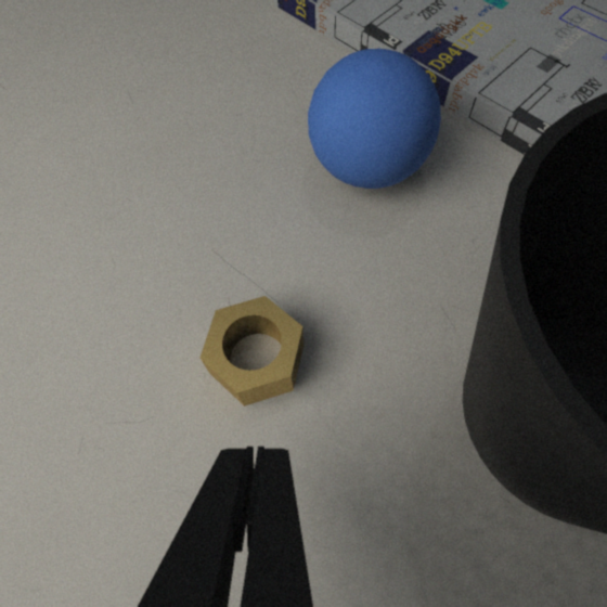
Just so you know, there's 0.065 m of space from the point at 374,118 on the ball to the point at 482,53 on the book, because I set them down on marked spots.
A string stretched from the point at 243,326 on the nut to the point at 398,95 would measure 0.066 m.
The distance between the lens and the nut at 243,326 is 0.122 m.
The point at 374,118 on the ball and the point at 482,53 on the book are 0.065 m apart.
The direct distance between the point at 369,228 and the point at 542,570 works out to 0.091 m.
